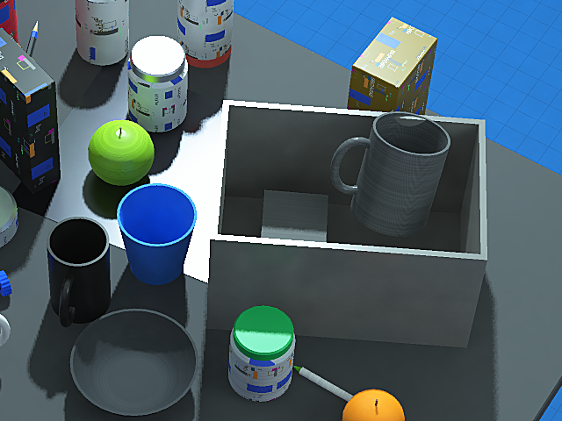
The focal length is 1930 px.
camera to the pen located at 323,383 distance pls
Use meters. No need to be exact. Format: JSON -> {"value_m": 2.2}
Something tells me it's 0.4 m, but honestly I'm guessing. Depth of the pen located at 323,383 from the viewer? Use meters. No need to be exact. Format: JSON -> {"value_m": 2.2}
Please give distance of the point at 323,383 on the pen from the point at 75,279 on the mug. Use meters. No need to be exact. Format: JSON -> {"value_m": 0.3}
